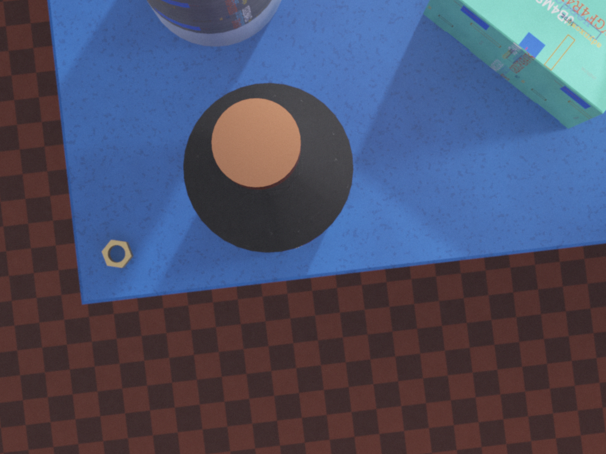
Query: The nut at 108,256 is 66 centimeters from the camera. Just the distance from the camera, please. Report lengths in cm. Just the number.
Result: 66
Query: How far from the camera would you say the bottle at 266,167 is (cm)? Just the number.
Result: 36.1
